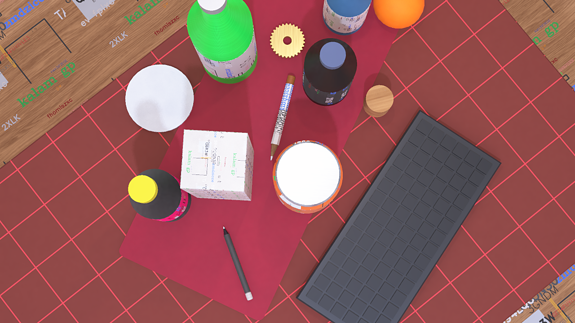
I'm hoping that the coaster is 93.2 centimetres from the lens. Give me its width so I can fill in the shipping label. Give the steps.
Distance ≈ 124.7 cm
Edges: (135, 122), (183, 74)
Span in pixels = √((183 − 135)² + (122 − 74)²) = 68 px
Focal length ≈ 920 px
True span = distance × span in pixels / focal length = 124.7 × 68 / 920 = 9.2 cm
